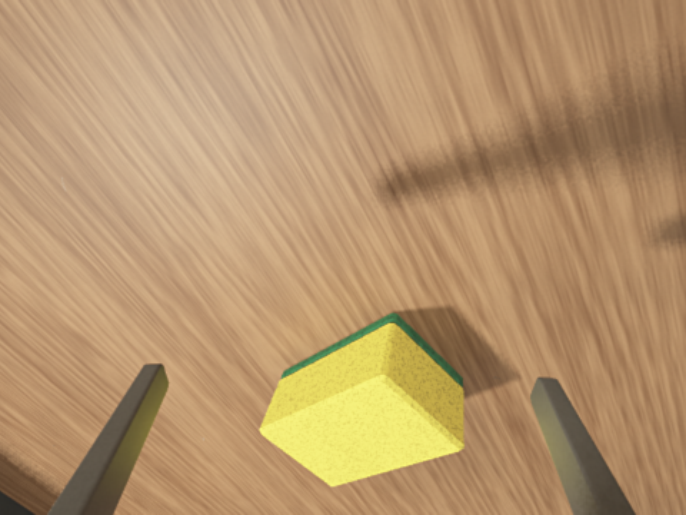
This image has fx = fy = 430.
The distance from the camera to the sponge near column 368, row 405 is 18.5 cm.
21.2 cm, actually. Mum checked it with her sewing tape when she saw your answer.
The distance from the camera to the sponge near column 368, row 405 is 21.2 cm.
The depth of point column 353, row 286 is 23.1 cm.
